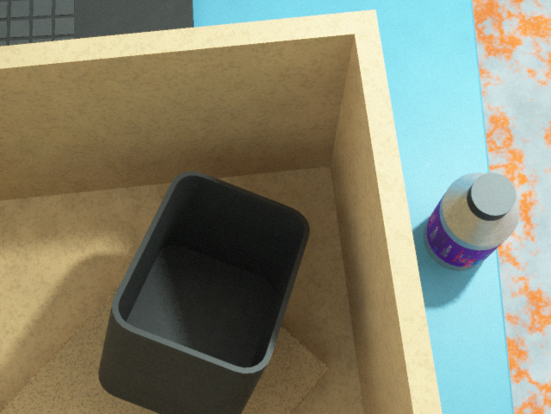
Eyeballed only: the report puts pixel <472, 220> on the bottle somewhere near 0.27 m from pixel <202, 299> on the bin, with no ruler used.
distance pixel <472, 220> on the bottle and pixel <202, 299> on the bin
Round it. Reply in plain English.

They're about 0.2 m apart.

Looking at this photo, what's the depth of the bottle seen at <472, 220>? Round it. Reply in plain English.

The camera is 0.55 m from the bottle seen at <472, 220>.

